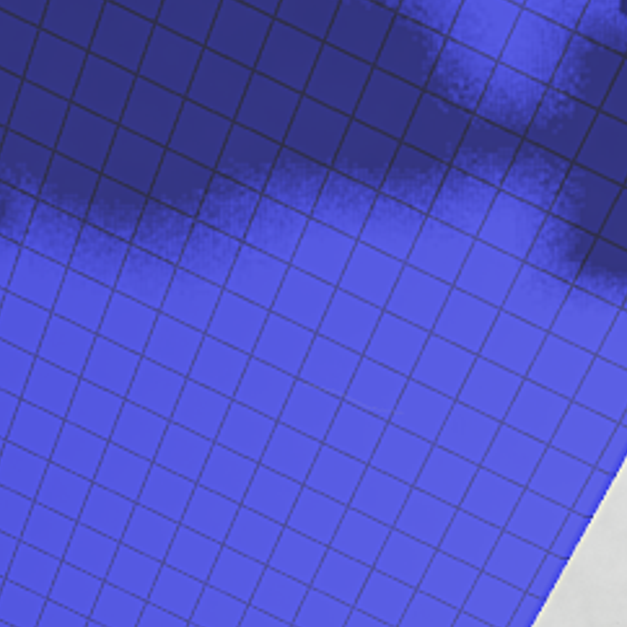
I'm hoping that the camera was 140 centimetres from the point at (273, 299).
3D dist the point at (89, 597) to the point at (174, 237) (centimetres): 7.9
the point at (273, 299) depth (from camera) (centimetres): 18
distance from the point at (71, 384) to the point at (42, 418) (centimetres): 1
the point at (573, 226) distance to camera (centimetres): 16.4
